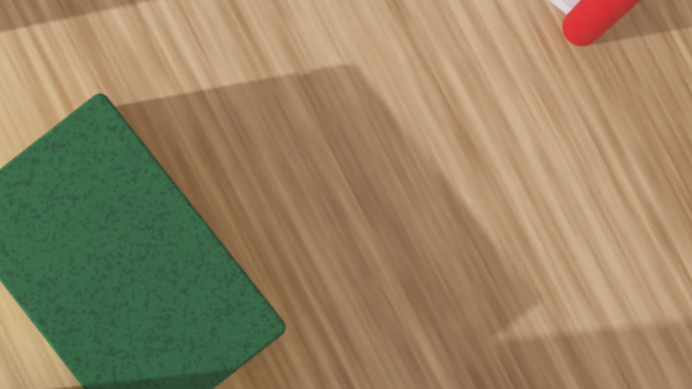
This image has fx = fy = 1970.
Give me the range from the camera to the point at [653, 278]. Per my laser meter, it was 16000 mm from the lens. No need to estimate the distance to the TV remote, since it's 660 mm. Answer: Roughly 662 mm. The 16000 mm figure must have the wrong number or unit.
